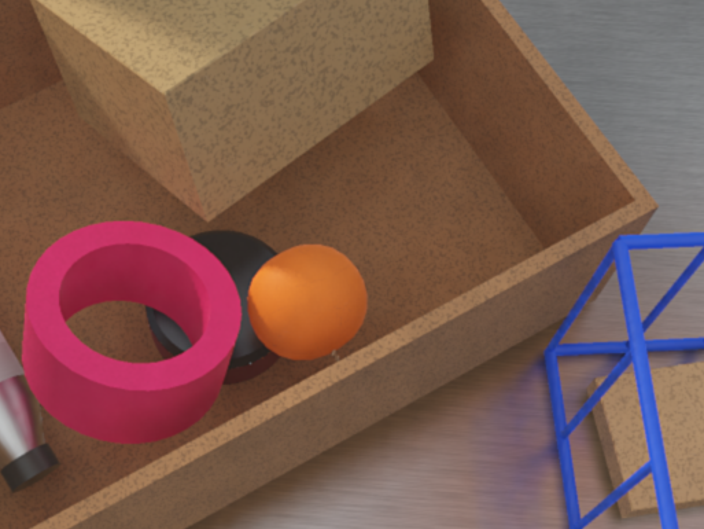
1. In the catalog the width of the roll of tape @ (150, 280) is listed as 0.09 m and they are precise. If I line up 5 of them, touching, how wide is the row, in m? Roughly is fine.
0.45
